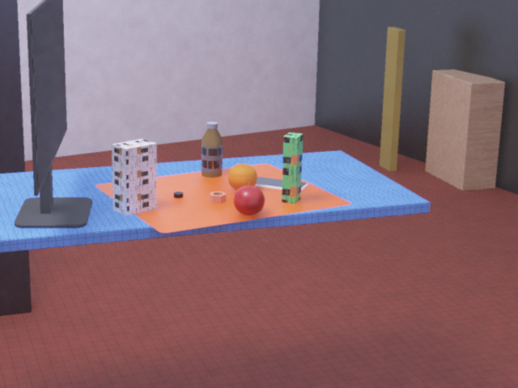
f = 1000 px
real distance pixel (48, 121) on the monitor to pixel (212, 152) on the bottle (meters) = 0.6
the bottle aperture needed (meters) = 0.06
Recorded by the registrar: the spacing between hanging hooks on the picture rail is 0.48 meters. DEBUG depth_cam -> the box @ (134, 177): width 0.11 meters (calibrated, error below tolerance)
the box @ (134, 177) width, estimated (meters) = 0.11
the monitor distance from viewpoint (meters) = 2.35
